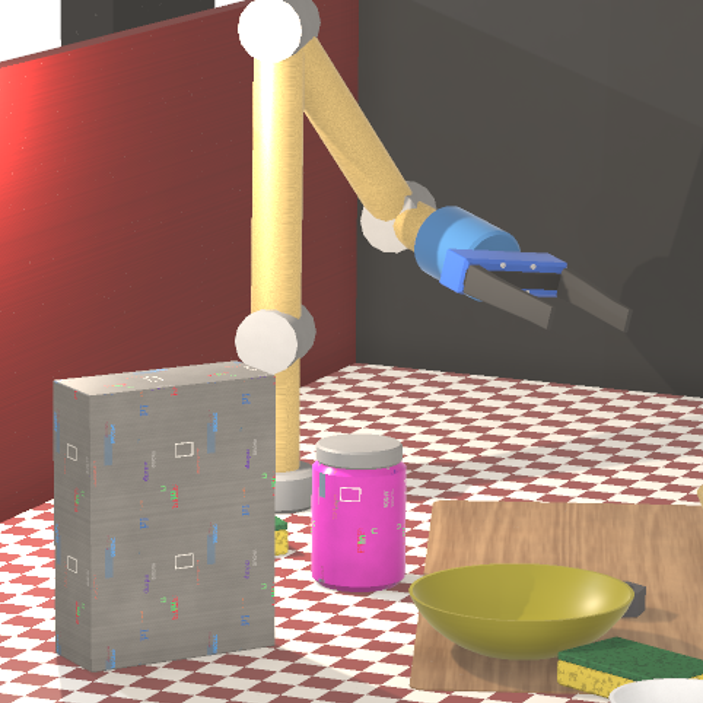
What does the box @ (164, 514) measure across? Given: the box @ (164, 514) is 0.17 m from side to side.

Based on your figure, 0.17 m.

